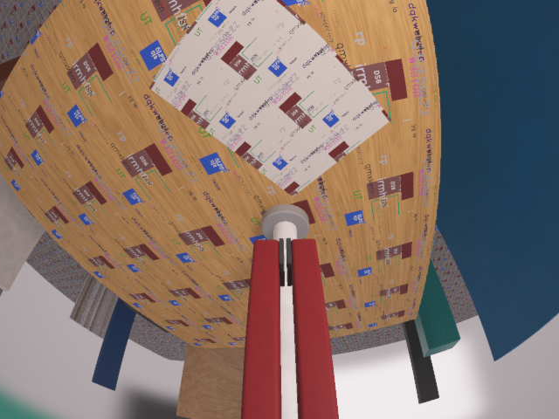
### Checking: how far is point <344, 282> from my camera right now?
619 millimeters.

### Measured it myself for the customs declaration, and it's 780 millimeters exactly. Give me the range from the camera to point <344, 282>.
780 millimeters.

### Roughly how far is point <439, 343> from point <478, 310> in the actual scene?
939 millimeters.

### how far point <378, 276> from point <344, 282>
116 millimeters.

